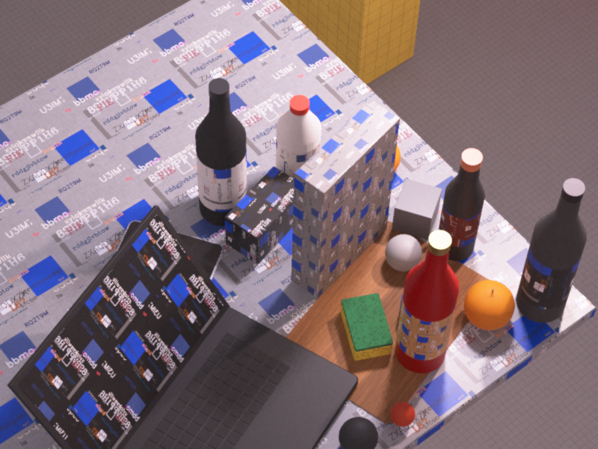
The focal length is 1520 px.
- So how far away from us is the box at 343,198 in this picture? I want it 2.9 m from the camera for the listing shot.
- approximately 2.16 m
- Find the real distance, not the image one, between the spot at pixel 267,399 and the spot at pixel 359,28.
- approximately 1.46 m
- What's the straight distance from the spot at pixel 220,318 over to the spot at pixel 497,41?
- approximately 1.69 m
